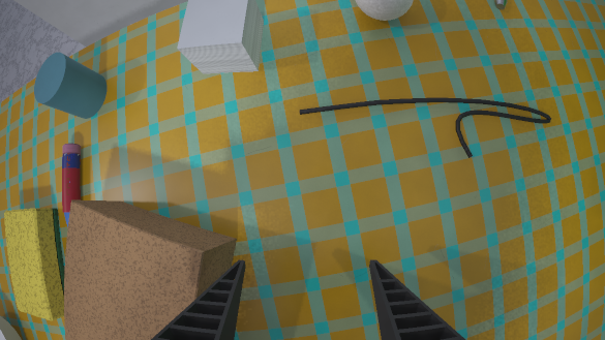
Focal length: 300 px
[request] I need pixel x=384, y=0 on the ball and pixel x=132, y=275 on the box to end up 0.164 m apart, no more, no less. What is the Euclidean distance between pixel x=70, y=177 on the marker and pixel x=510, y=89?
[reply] 0.352 m
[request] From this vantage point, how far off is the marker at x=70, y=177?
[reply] 0.199 m
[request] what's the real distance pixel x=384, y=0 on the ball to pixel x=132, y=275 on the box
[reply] 0.221 m
